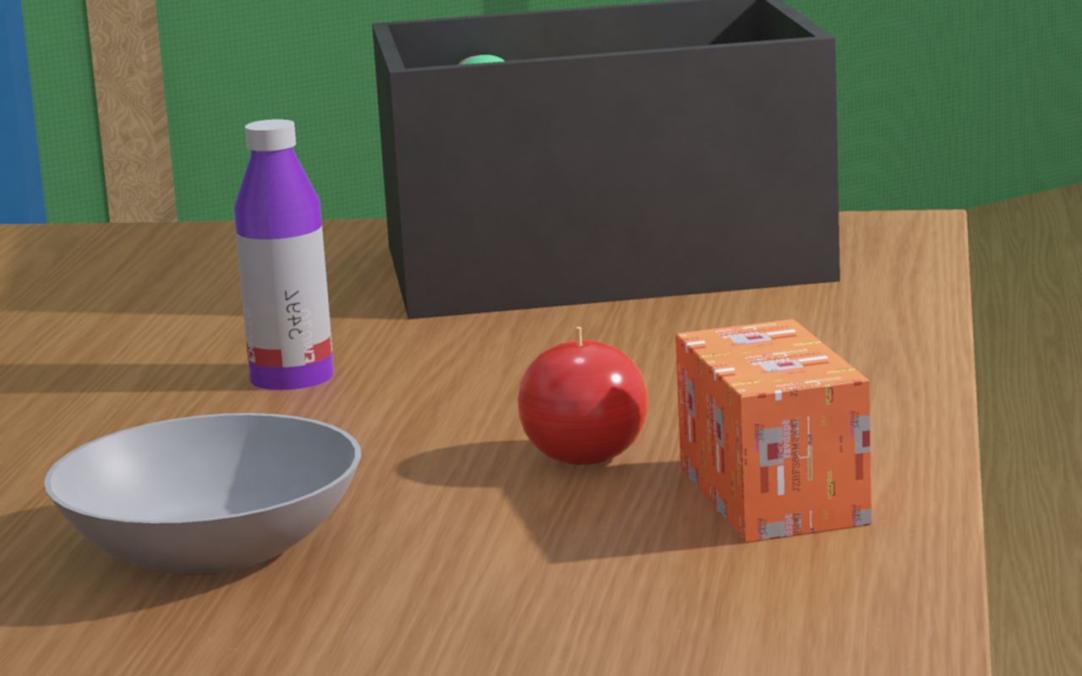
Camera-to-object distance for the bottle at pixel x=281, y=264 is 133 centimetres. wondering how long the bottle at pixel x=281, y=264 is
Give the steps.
Distance from the camera = 133.0 cm, as given
Edges: (268, 120), (293, 389)
Size in pixels = sqrt((293 - 268)^2 + (389 - 120)^2) = 270 px
Focal length ≈ 2450 px
Actual size = distance from the camera * size in pixels / focal length = 133.0 * 270 / 2450 = 14.7 cm
